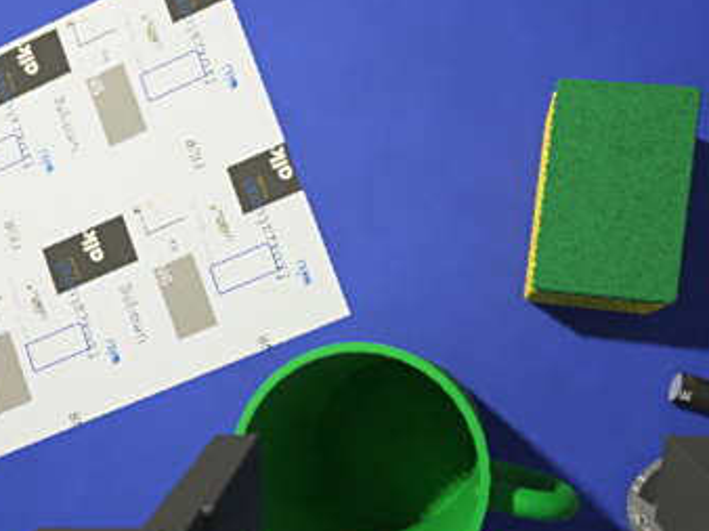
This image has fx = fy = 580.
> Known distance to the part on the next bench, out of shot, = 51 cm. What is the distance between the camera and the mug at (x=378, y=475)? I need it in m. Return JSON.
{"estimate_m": 0.273}
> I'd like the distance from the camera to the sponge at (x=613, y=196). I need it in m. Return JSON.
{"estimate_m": 0.242}
